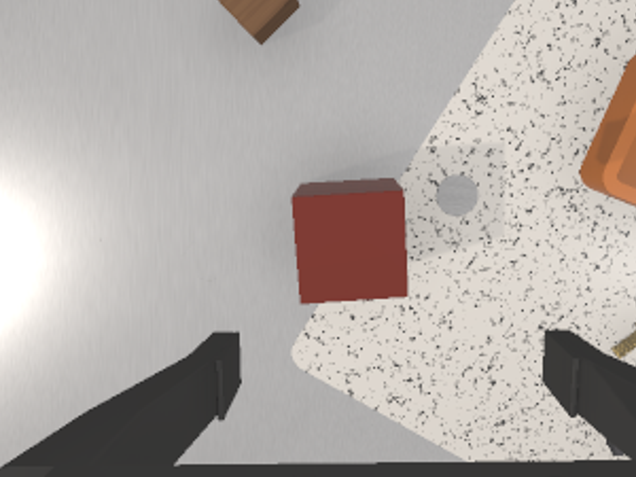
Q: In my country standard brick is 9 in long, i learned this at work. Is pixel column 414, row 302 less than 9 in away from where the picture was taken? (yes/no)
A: no
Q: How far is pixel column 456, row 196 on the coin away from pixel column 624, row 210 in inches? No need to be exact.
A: 4
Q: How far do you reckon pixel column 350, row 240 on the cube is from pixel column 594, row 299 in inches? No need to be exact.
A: 6
